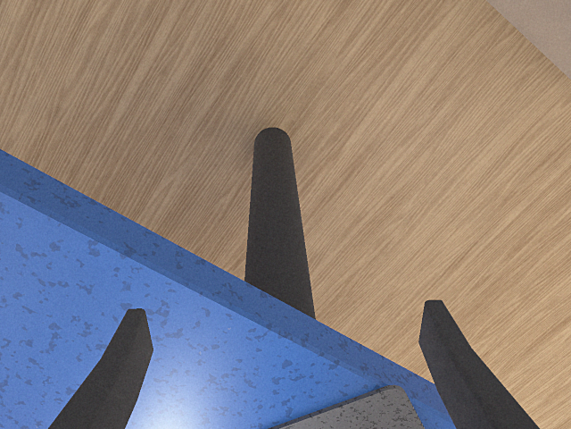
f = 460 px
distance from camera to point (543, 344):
1459 millimeters.
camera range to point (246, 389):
249 millimeters.
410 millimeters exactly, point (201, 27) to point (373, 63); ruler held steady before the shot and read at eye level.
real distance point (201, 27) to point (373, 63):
410 millimeters.
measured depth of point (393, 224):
1301 millimeters.
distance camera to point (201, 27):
1037 millimeters.
